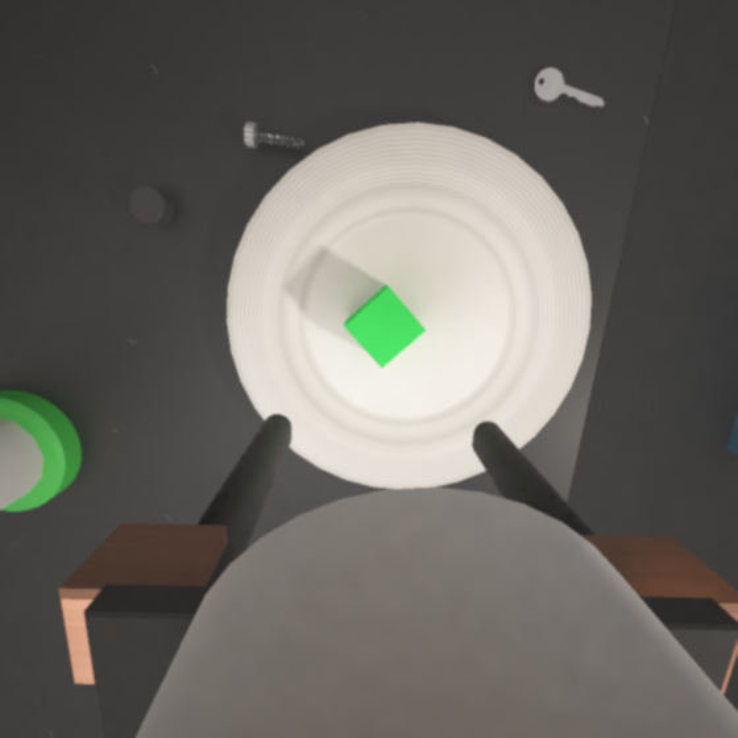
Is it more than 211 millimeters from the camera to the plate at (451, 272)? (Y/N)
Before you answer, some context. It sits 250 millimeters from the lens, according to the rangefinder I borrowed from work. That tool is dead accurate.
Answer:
Y
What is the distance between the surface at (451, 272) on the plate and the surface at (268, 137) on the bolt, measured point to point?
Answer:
About 133 millimeters
